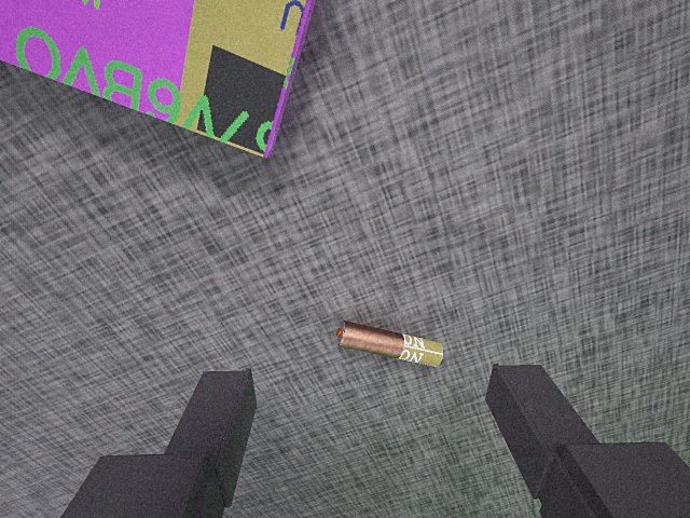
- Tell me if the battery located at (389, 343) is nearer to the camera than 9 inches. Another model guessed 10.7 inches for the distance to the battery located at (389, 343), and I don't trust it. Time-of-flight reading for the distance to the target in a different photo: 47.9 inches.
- Yes
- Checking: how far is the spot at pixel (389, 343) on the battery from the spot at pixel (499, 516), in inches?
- It's about 6.9 inches.
